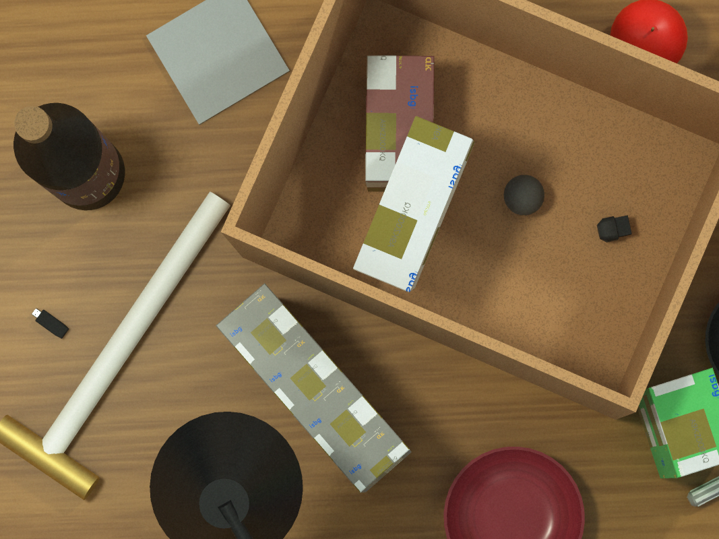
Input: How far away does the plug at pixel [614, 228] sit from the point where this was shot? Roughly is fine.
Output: 2.1 meters
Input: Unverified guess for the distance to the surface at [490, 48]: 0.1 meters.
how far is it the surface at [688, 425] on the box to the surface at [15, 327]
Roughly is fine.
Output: 0.7 meters
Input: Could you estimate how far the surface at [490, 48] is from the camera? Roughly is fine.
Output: 2.2 meters
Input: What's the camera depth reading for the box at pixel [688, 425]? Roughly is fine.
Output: 2 meters
